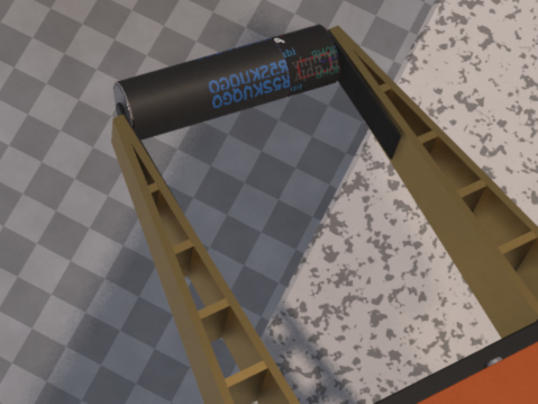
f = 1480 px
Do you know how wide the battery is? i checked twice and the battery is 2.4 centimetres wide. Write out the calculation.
Physical span = 2.4 cm (from the question)
No estimate is needed, so the answer is 2.4 cm.
